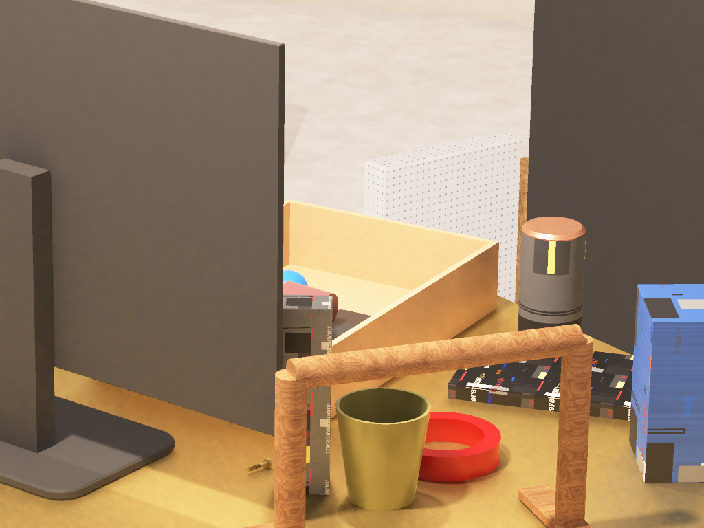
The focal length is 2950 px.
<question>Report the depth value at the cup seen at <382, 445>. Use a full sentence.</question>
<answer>The depth of the cup seen at <382, 445> is 2.62 metres.</answer>
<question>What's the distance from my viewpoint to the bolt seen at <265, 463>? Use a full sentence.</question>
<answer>The bolt seen at <265, 463> has a depth from the camera of 2.73 metres.</answer>
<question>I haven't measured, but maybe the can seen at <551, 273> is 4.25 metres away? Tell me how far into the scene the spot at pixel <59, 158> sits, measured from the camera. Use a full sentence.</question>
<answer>The spot at pixel <59, 158> is at a depth of 2.65 metres.</answer>
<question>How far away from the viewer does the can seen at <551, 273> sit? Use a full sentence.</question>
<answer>The camera sees the can seen at <551, 273> at a depth of 3 metres.</answer>
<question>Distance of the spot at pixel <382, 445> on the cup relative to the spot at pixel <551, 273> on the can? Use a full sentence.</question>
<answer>The spot at pixel <551, 273> on the can and the spot at pixel <382, 445> on the cup are 0.45 metres apart.</answer>
